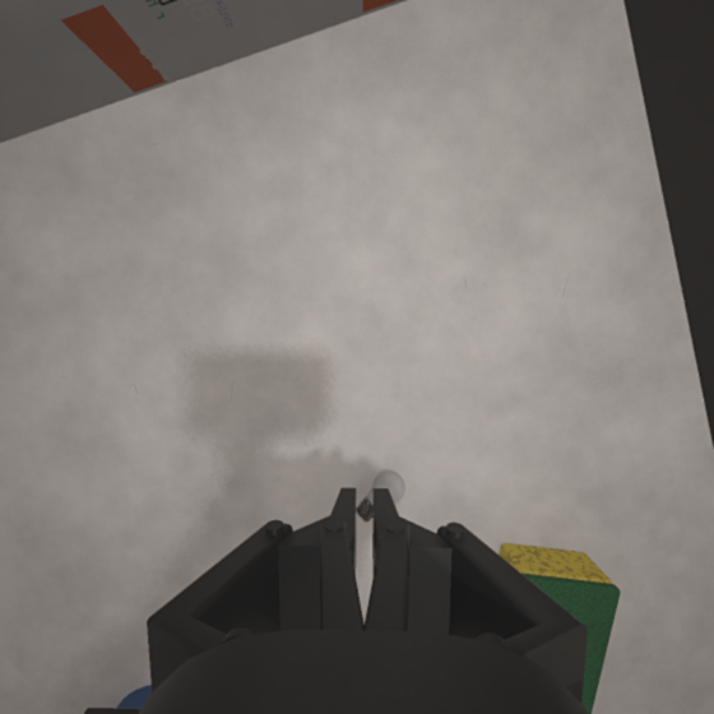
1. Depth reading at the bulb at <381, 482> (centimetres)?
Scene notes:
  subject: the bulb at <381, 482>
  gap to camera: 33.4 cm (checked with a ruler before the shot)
33.4 cm
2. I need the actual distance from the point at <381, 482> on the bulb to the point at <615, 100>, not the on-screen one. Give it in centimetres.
Approximately 39 cm
